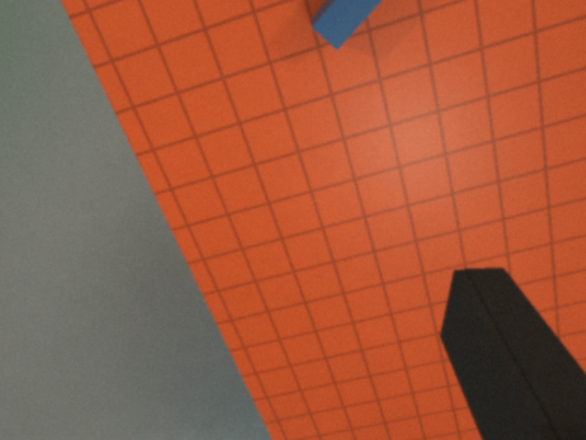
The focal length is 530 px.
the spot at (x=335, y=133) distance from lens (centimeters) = 32.2
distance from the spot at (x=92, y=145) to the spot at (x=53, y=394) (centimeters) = 77
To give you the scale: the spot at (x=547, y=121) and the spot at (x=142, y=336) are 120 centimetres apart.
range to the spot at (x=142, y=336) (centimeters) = 133.6
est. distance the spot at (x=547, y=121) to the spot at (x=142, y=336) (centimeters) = 120
